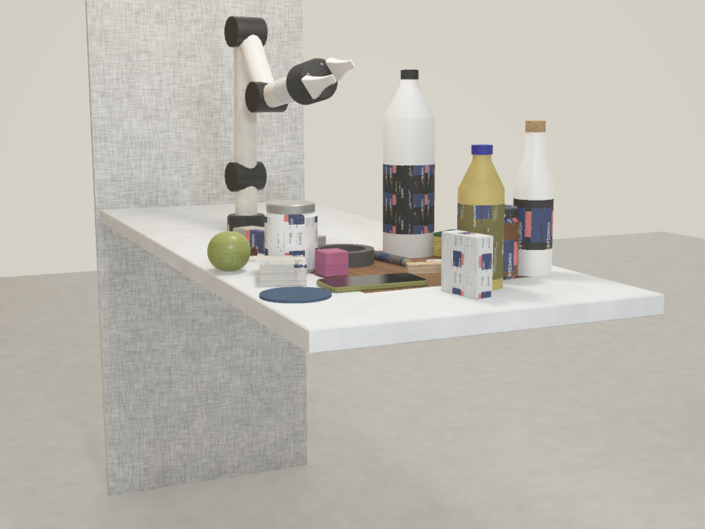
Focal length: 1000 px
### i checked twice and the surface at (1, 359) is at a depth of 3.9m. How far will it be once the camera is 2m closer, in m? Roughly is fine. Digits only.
1.9

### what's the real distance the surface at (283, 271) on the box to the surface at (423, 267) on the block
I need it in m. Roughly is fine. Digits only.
0.2

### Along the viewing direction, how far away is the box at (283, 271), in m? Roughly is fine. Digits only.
1.4

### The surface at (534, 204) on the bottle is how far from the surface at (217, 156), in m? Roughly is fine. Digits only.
1.2

